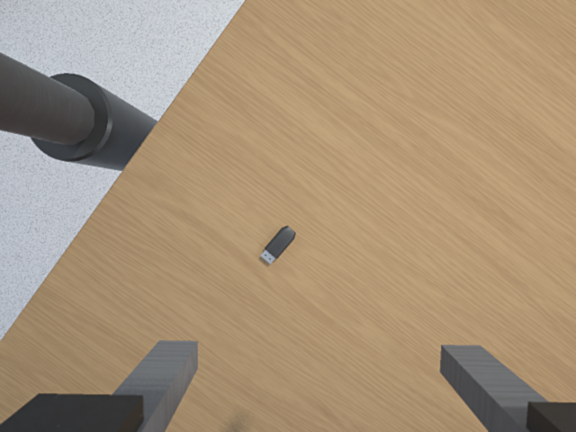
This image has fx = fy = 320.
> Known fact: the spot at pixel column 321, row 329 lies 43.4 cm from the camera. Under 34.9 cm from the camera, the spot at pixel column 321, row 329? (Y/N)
N
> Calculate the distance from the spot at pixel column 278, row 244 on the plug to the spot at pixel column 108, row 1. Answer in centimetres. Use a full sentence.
The Euclidean distance from the spot at pixel column 278, row 244 on the plug to the spot at pixel column 108, row 1 measures 136.3 cm.
